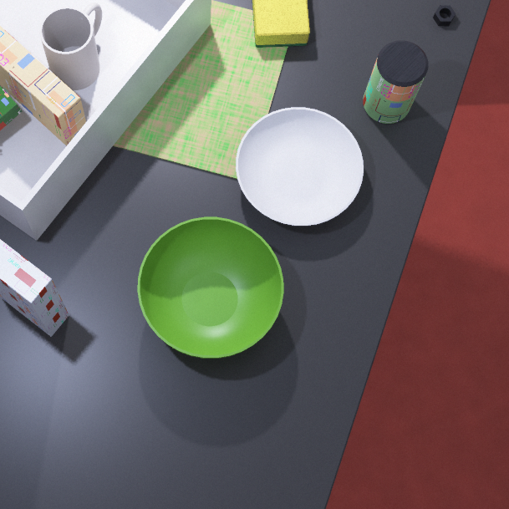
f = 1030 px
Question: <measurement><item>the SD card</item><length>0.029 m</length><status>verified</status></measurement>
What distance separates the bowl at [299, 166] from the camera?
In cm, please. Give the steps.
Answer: Real size ≈ 16.9 cm
Edge pixels: (236, 166), (363, 166)
Apparent size = 363 - 236 = 127 px
Distance from the camera = focal length · real size / apparent size = 1030 · 16.9 / 127 = 137.1 cm
